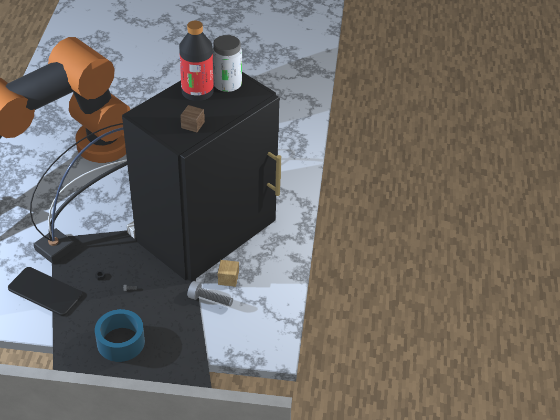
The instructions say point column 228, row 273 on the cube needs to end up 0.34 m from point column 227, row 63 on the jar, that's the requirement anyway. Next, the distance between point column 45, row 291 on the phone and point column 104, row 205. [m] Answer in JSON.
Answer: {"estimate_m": 0.29}
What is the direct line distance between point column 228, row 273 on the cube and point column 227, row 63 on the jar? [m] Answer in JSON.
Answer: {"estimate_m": 0.46}
